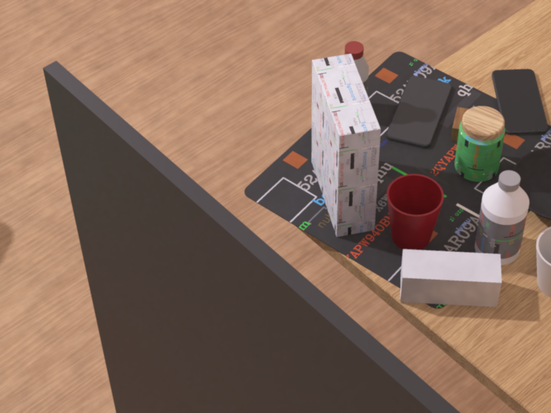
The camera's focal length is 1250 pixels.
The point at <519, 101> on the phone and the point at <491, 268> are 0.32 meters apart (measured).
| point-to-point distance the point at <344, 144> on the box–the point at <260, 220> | 0.87 meters. |
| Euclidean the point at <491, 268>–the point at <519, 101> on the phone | 0.32 meters. |
